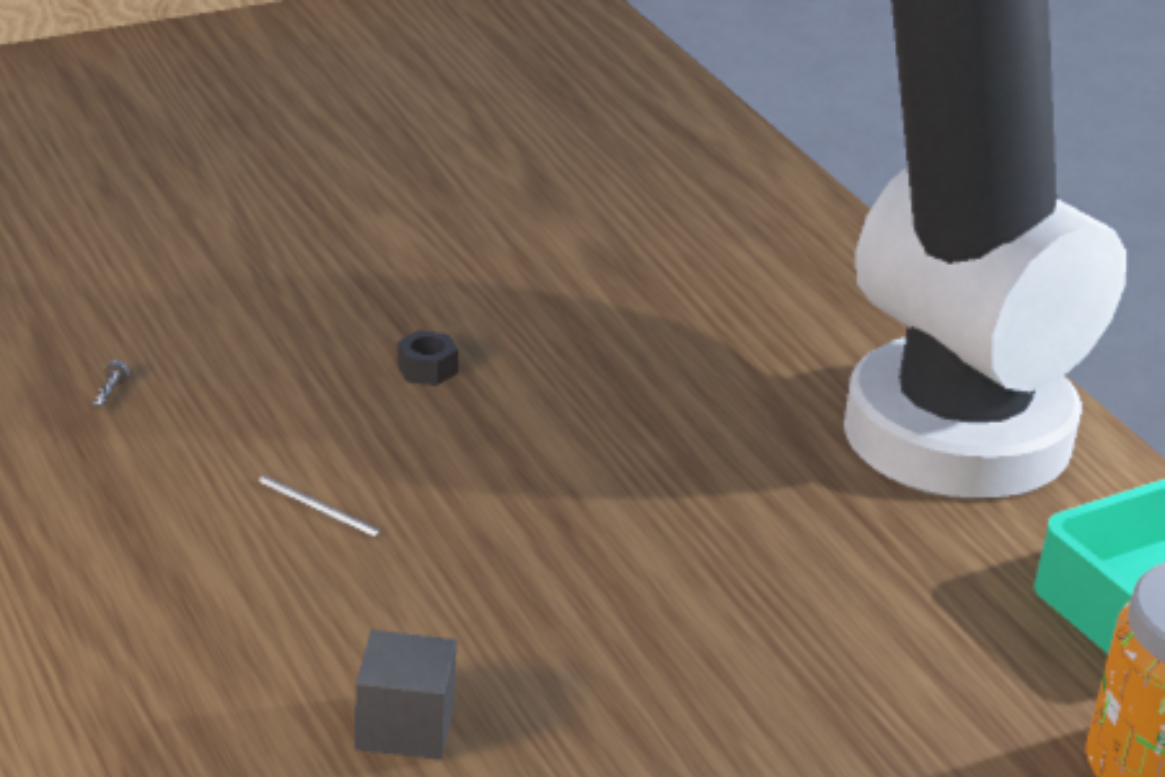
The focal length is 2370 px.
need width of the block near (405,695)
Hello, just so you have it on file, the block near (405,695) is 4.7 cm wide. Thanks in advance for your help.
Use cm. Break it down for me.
True span = 4.7 cm (your figure)
Answer: 4.7 cm
